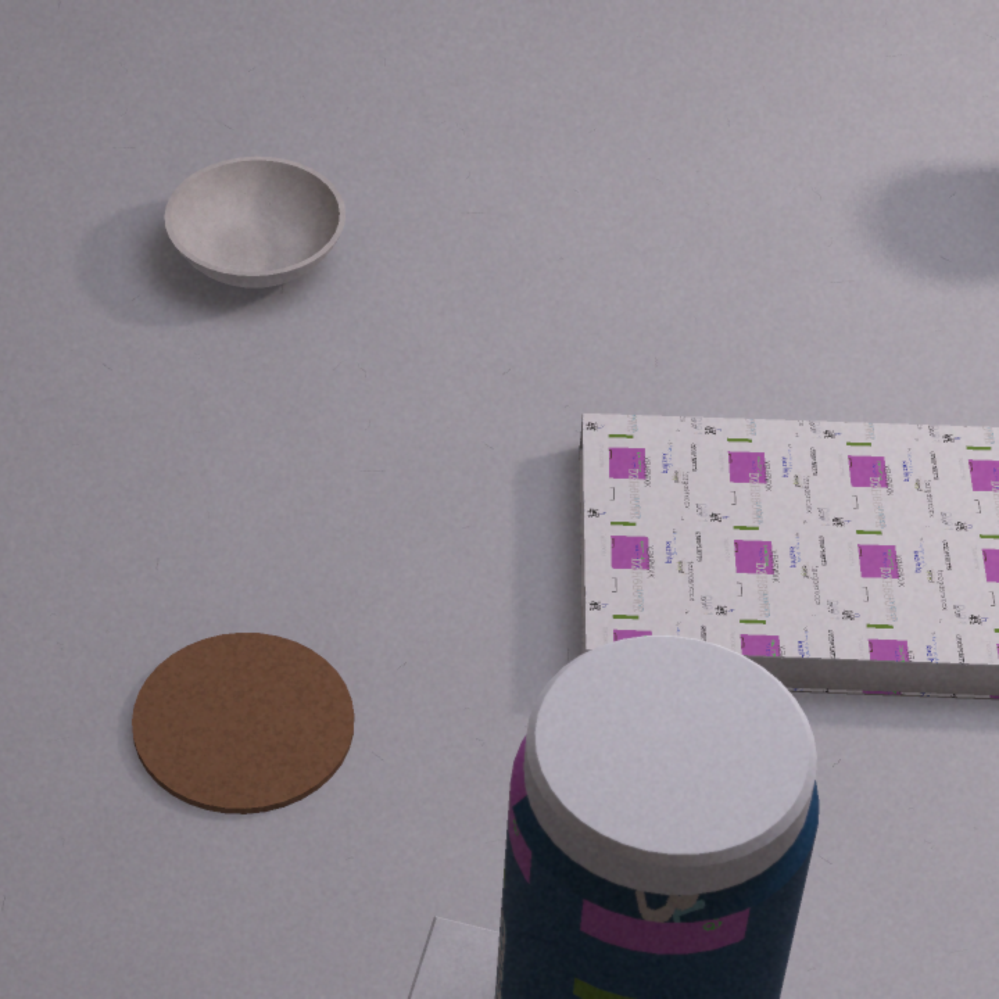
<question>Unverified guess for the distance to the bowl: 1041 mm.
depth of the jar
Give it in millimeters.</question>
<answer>583 mm</answer>
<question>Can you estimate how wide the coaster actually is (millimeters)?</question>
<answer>94 mm</answer>
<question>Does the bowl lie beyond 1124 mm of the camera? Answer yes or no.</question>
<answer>yes</answer>
